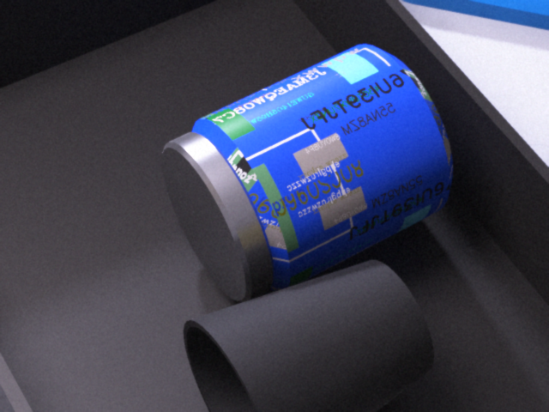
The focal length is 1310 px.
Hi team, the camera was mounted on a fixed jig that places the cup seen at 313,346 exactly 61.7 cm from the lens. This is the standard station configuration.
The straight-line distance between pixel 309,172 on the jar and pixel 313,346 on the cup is 9.5 cm.
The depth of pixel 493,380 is 70.6 cm.
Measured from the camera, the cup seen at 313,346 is 61.7 cm away.
